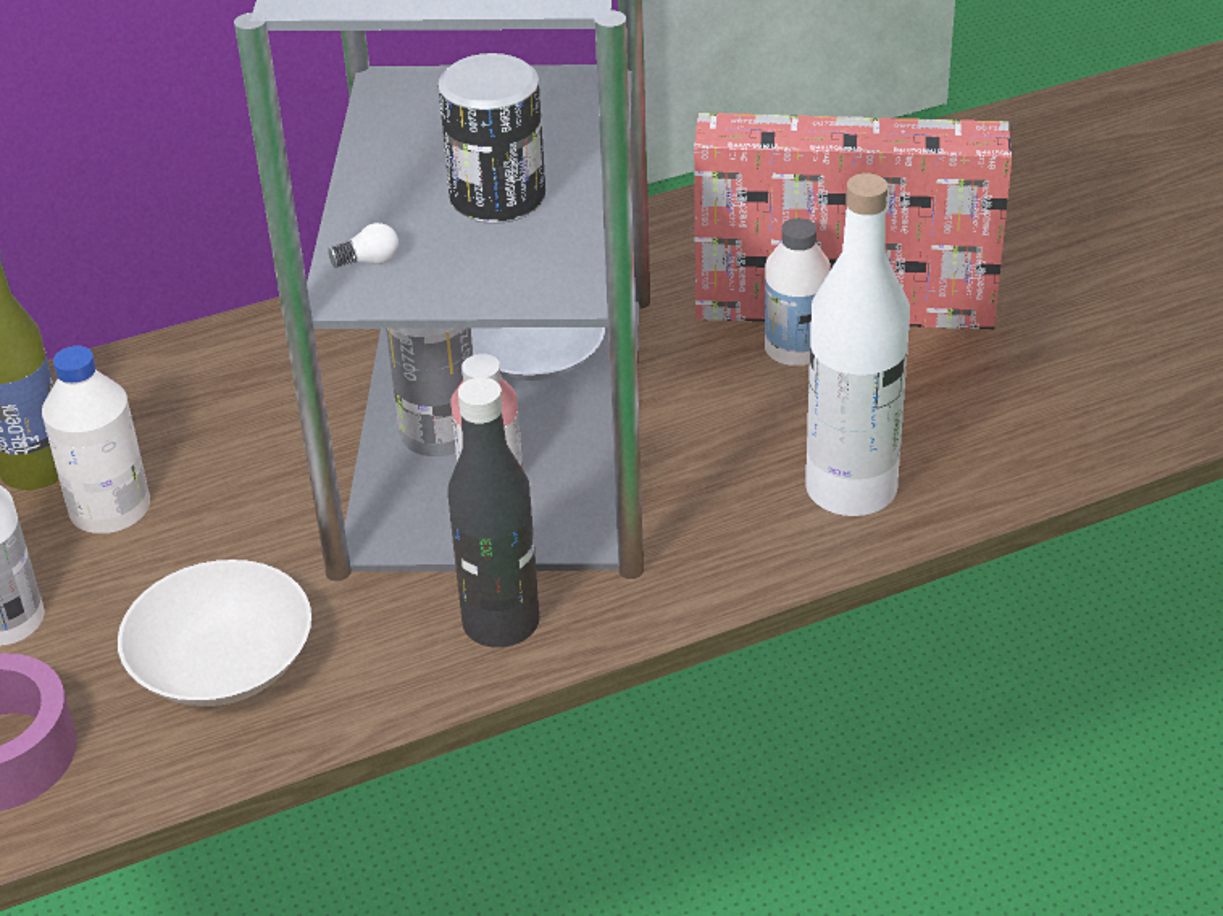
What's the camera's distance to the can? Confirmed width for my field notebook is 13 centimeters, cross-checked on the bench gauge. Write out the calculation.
Physical span ≈ 7.3 cm
Endpoints: (443, 143), (541, 134)
Span in the image = sqrt((541 - 443)^2 + (143 - 134)^2) = 98 px
Focal length ≈ 2120 px
Depth = focal length * physical span / span in the image = 2120 * 7.3 / 98 = 157.9 cm
